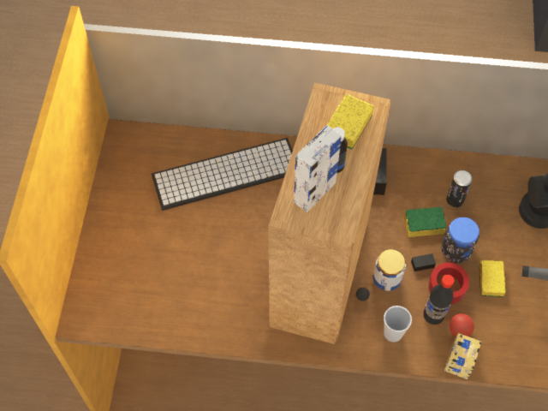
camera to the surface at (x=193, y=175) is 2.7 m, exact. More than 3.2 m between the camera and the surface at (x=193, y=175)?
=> no
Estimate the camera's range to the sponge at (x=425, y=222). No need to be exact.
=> 2.6 m
